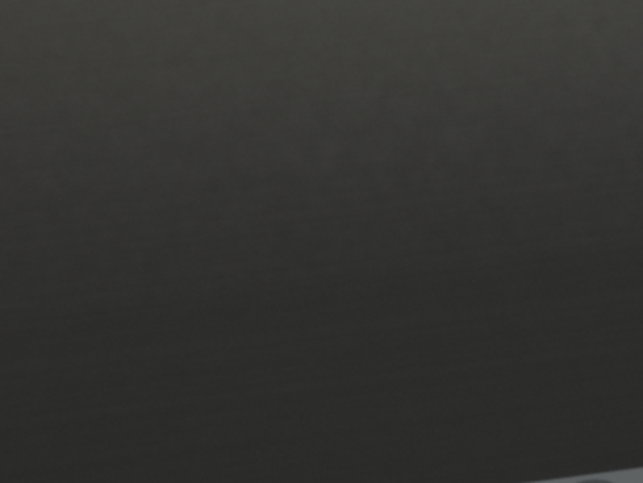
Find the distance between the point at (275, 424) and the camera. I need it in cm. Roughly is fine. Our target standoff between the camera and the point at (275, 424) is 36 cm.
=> I'd estimate 94 cm.
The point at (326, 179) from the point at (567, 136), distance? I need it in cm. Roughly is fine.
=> That's roughly 7 cm.
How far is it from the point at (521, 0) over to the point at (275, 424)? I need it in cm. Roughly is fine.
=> It's about 15 cm.
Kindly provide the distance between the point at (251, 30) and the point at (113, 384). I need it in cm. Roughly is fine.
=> Estimated: 11 cm.
